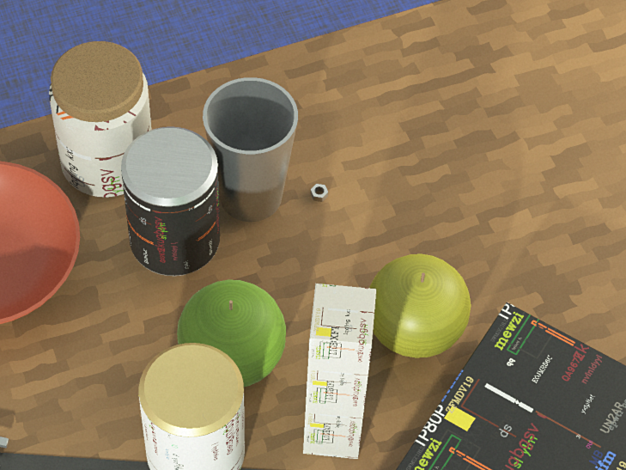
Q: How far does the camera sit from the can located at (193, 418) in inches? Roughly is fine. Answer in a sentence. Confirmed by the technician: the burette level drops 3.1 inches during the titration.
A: The can located at (193, 418) sits about 46 inches away.
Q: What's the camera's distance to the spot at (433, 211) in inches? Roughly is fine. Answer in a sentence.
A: Its depth is about 55 inches.
